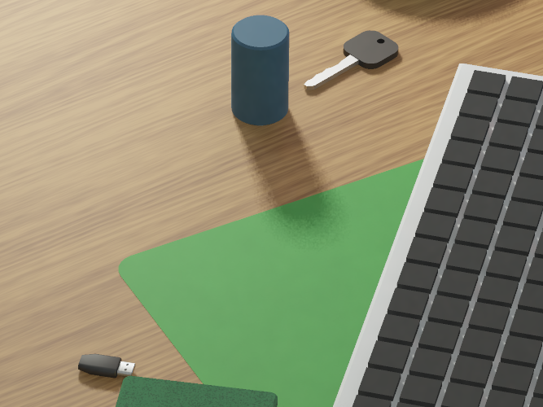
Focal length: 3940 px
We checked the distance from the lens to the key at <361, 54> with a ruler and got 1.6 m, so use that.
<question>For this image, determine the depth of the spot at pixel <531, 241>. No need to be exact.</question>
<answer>The depth is 1.5 m.</answer>
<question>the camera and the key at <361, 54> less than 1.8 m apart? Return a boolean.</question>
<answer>true</answer>
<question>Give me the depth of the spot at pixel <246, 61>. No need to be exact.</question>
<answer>The depth is 1.5 m.</answer>
